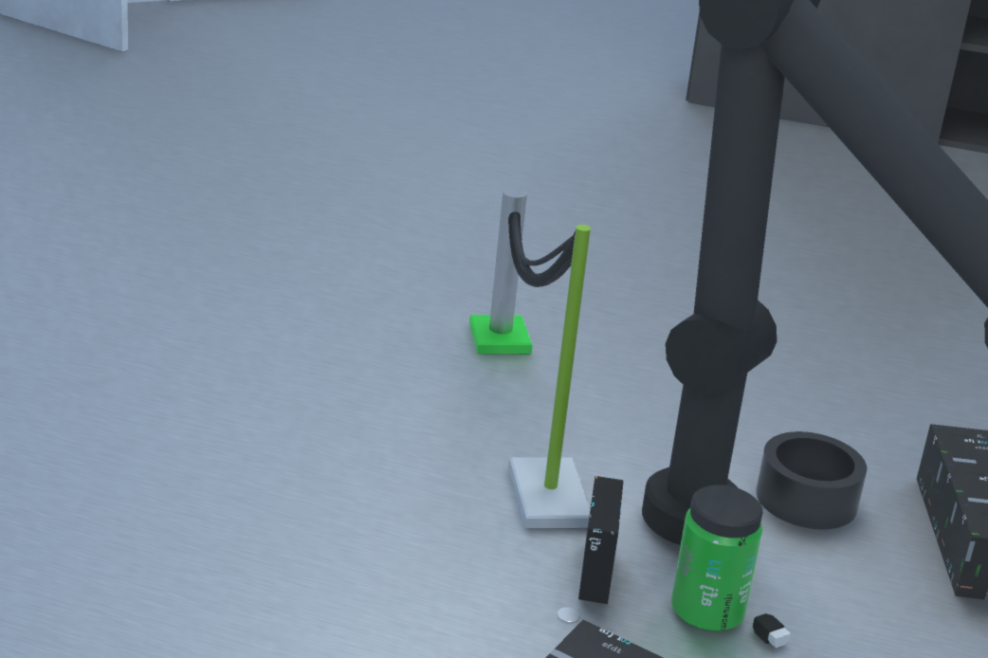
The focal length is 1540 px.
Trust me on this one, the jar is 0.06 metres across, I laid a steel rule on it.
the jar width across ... 0.06 metres
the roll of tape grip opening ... 0.09 metres
